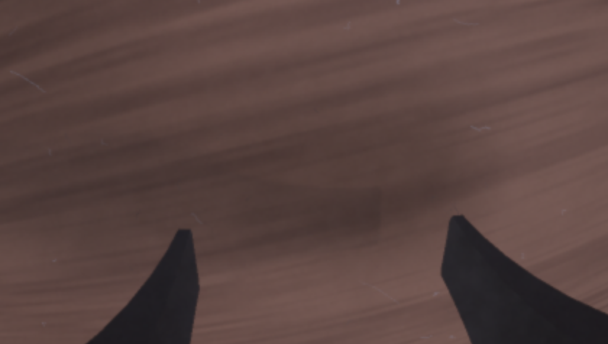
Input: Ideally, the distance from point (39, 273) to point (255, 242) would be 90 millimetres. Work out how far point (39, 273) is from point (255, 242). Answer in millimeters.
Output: 67
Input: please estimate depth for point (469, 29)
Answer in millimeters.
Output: 97
